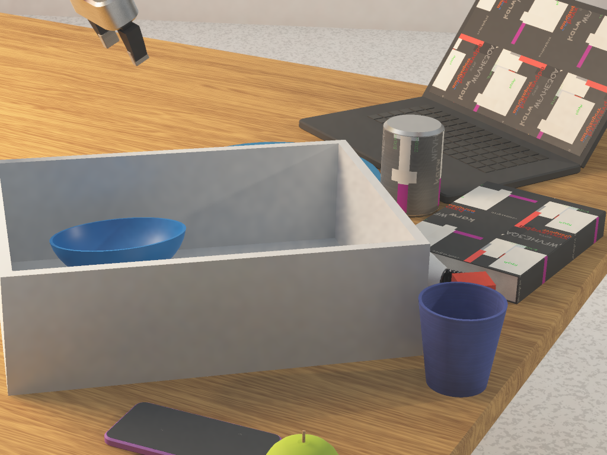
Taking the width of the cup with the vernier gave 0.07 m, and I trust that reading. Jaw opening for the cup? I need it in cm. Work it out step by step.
Real size ~ 7.0 cm (from the question)
So the width is 7.0 cm.
